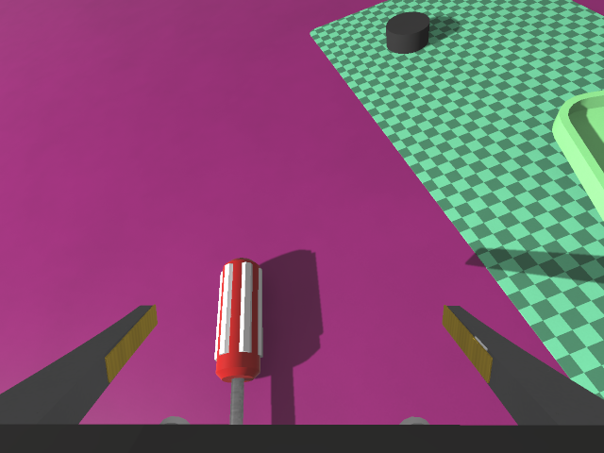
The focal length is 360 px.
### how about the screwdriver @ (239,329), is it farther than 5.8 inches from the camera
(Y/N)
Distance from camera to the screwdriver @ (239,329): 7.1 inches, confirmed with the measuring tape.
Y

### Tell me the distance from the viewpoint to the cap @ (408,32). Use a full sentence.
The distance from the camera to the cap @ (408,32) is 11.9 inches.

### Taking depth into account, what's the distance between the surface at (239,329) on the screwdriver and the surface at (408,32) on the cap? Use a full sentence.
As the crow flies, the surface at (239,329) on the screwdriver to the surface at (408,32) on the cap is 10.9 inches.

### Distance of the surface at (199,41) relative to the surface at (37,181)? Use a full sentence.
As the crow flies, the surface at (37,181) to the surface at (199,41) is 8.9 inches.

